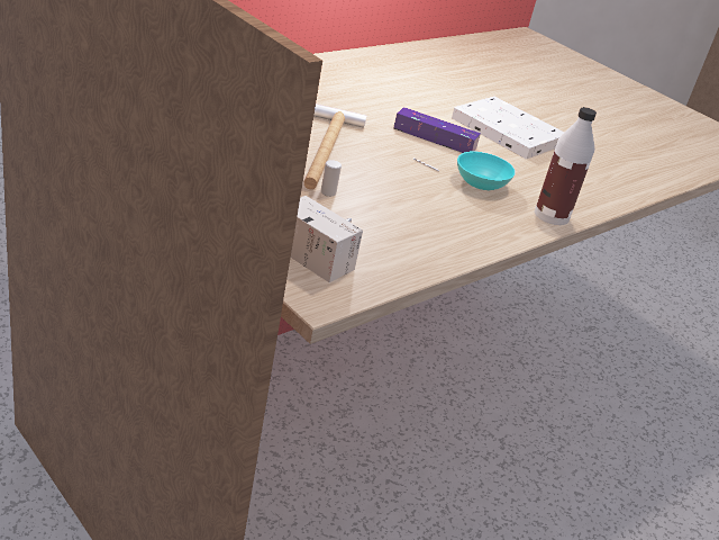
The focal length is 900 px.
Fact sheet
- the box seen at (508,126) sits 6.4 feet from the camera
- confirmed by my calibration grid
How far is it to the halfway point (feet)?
3.2 feet
